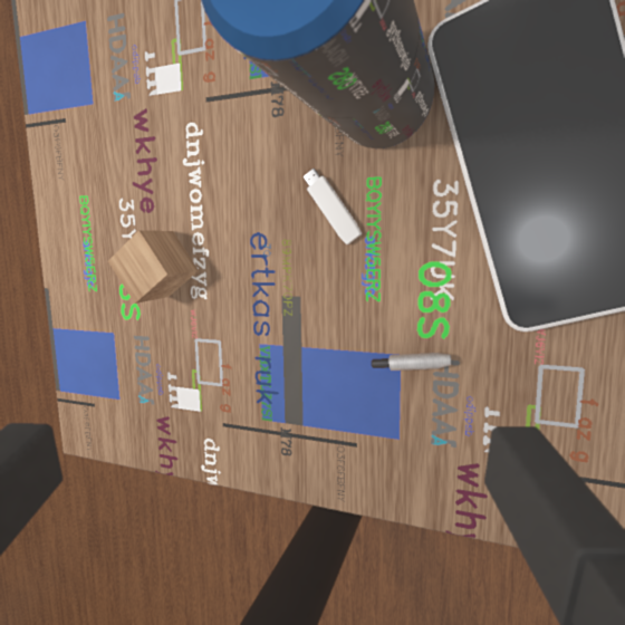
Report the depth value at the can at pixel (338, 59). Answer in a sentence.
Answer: In camera coordinates, the can at pixel (338, 59) has a depth of 4.8 inches.
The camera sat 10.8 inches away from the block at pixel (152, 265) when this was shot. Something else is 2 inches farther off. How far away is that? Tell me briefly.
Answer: It works out to 12.8 inches.
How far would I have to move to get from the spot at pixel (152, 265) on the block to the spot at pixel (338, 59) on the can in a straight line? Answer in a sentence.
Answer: The Euclidean distance from the spot at pixel (152, 265) on the block to the spot at pixel (338, 59) on the can measures 7.4 inches.
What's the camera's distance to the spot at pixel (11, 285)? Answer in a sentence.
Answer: The camera is separated from the spot at pixel (11, 285) by 57.2 inches.
